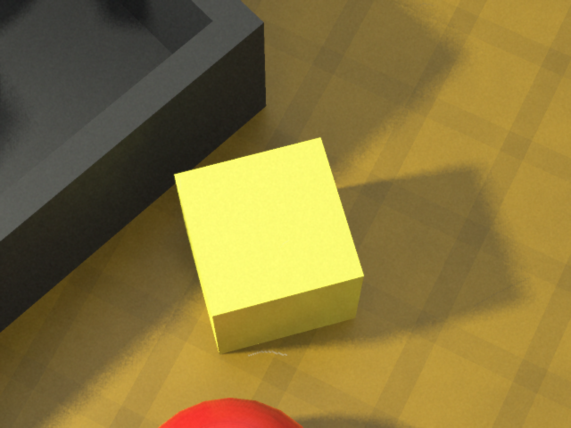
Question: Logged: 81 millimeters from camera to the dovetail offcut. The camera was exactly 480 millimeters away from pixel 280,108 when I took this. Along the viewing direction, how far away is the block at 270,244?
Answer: 408 millimeters.

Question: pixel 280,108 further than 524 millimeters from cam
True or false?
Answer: False

